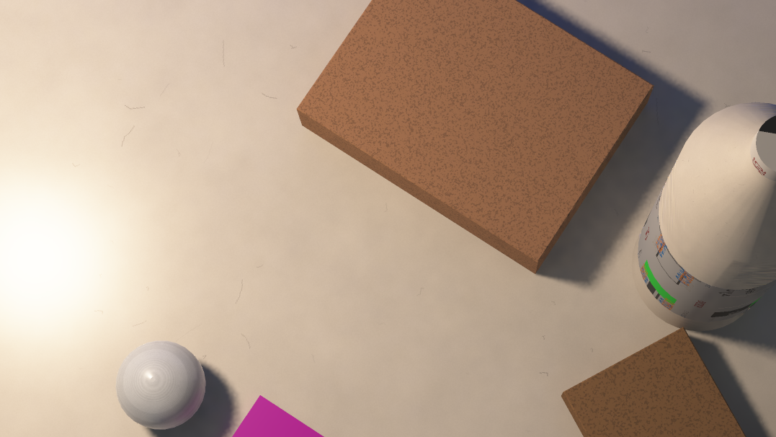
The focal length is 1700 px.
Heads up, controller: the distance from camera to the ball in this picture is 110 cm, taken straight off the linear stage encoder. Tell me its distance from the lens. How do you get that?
Distance from the camera = 110.0 cm (your figure)
No estimate is needed, so the answer is 110.0 cm.
